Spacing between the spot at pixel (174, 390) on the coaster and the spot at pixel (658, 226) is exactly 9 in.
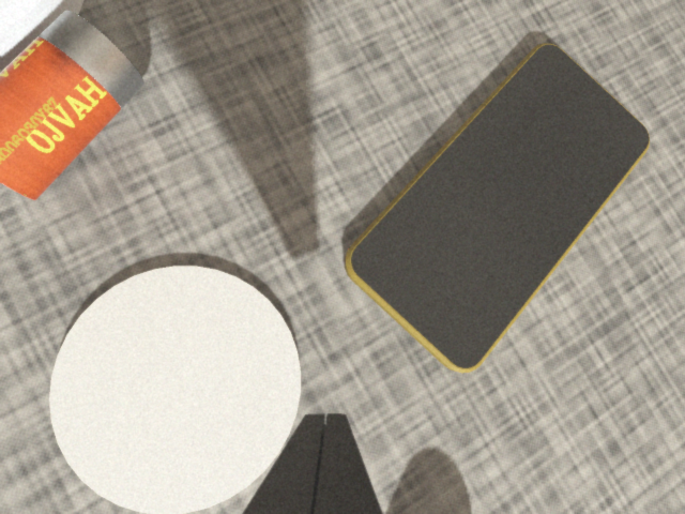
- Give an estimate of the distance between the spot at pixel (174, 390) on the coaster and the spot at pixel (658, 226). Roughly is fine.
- 9 in
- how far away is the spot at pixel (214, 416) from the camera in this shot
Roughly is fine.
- About 6 in
